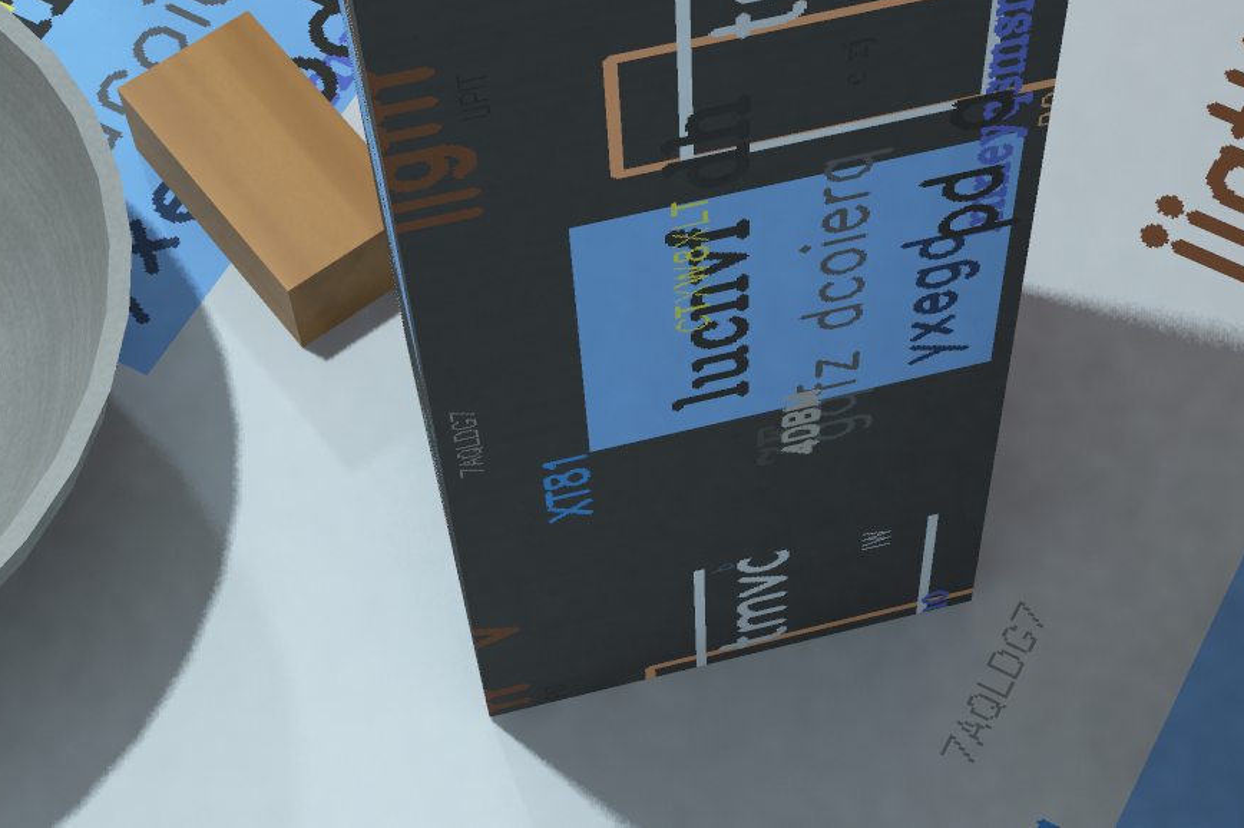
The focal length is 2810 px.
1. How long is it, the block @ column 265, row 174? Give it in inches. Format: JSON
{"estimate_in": 1.9}
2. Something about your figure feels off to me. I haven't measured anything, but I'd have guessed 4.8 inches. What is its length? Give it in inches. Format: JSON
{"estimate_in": 1.9}
